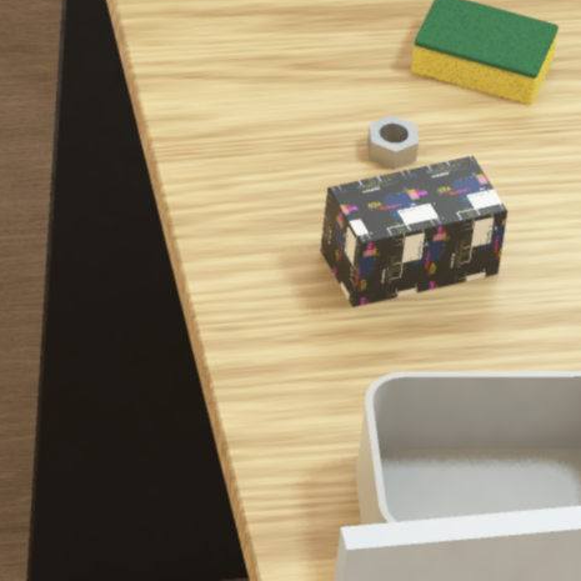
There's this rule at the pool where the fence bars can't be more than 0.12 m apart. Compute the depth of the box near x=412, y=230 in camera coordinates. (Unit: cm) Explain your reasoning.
Physical size ≈ 15.2 cm
Edge pixels: (322, 251), (507, 209)
Size in pixels = sqrt((507 - 322)^2 + (251 - 209)^2) = 190 px
Focal length ≈ 4590 px
Depth = focal length * physical size / size in pixels = 4590 * 15.2 / 190 = 367.2 cm
